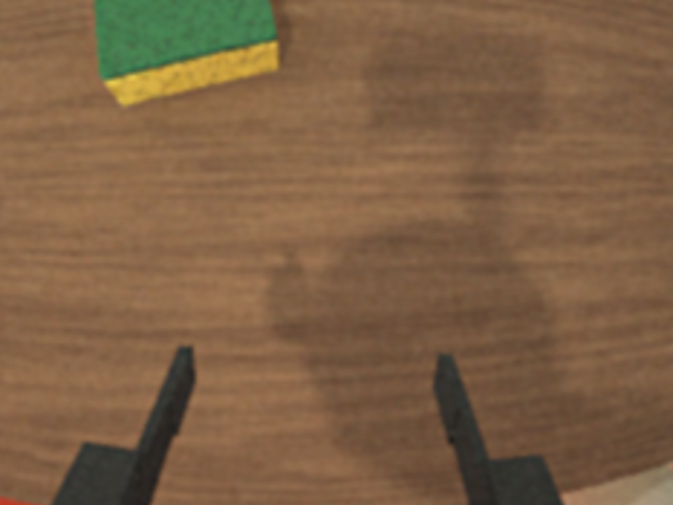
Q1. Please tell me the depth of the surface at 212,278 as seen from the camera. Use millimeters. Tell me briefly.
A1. Maybe 270 millimetres.

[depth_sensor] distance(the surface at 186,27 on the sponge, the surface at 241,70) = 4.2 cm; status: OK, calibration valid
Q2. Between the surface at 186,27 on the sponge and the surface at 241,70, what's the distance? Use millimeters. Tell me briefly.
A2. Straight line: 42 millimetres.

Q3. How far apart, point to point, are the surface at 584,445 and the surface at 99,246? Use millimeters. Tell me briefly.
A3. Straight line: 309 millimetres.

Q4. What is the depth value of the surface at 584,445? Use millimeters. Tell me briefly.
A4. 278 millimetres.

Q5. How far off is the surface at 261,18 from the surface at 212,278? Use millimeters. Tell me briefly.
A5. Straight line: 139 millimetres.

